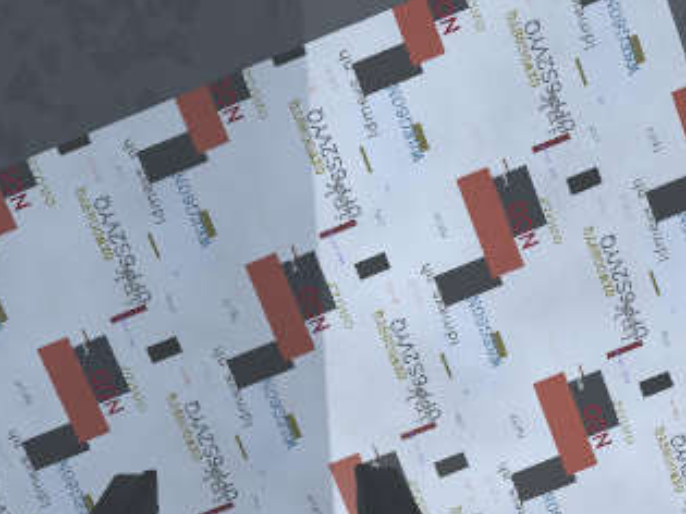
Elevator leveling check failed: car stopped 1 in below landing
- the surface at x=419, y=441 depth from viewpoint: 9 in
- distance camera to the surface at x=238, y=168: 8 in
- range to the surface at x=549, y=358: 9 in
